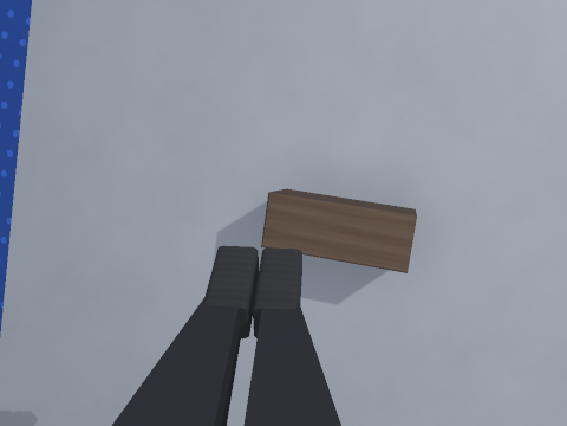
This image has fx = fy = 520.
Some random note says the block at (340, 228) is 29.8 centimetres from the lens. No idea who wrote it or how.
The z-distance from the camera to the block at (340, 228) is 31.4 centimetres.
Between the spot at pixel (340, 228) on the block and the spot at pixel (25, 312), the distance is 28.4 centimetres.
